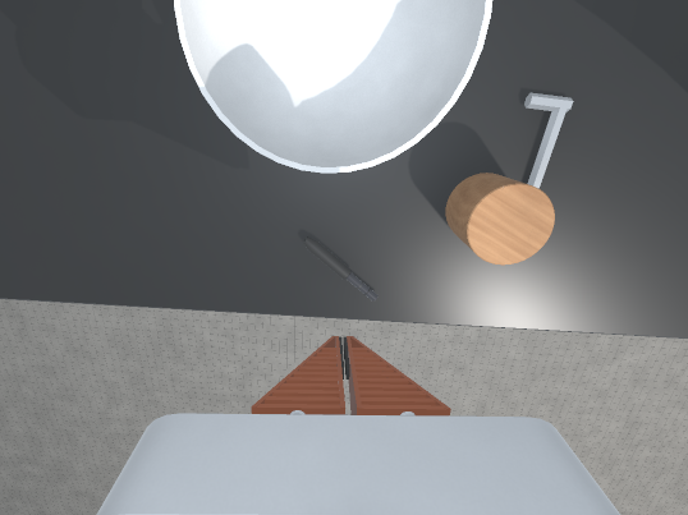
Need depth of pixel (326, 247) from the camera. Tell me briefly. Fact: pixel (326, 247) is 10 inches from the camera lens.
10 inches, going by the figure you gave.
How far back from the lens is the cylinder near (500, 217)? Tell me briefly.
7.8 inches from the camera.
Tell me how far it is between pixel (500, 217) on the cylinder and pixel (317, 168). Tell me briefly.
I get 4.2 inches.
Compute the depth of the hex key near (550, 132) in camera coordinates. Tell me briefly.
It's 8.7 inches away.
